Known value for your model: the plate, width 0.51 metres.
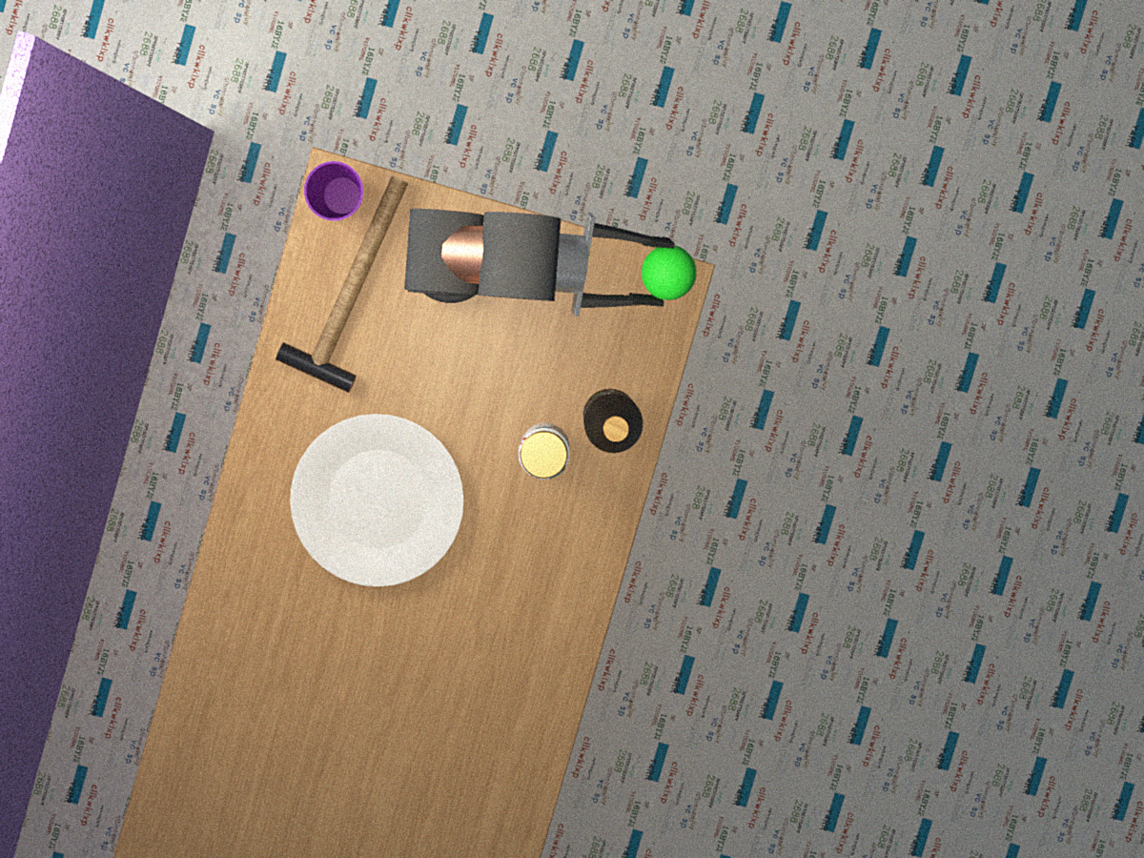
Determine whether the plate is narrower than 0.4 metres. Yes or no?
no
